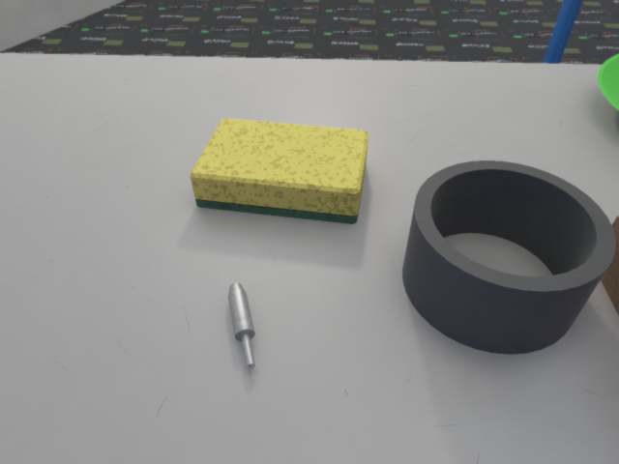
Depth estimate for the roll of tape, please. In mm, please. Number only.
277

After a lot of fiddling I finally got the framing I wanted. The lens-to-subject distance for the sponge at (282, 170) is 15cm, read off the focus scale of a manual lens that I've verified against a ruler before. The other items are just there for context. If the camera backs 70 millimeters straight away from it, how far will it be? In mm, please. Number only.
220

